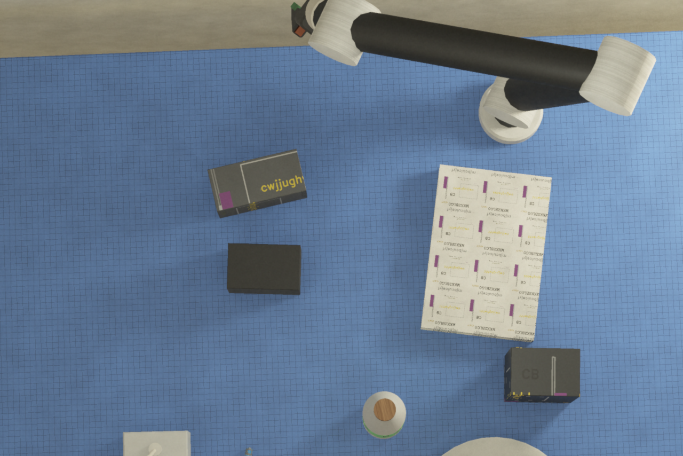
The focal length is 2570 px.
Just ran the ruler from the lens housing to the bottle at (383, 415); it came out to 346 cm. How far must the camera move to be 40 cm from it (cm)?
306
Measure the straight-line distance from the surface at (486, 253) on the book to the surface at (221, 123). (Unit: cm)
43
